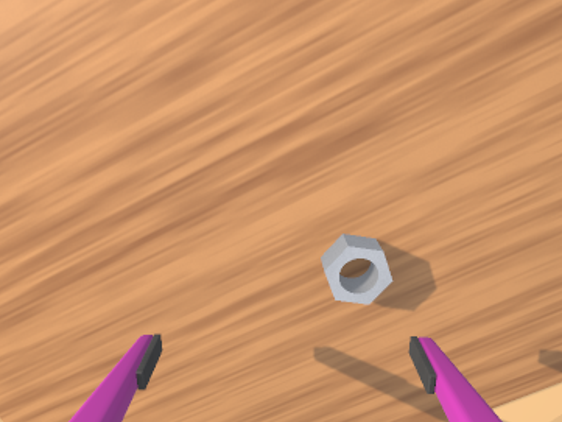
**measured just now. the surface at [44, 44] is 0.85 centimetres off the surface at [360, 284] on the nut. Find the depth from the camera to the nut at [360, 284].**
18.9 centimetres

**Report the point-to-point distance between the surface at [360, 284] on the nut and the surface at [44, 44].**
About 16 centimetres, going by the photo. Is 0.85 centimetres a typo?

